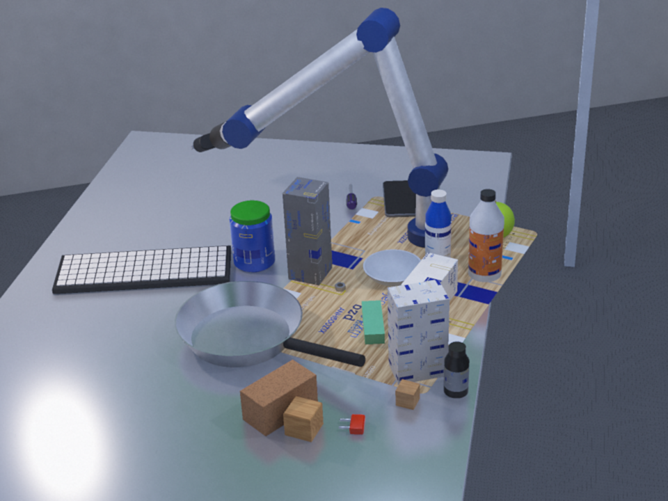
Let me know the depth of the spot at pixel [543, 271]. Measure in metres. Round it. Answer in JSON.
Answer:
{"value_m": 3.8}
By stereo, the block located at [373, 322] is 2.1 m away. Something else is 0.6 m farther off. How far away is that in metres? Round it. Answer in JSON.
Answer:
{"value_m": 2.7}
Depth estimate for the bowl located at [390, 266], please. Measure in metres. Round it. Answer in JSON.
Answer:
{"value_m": 2.3}
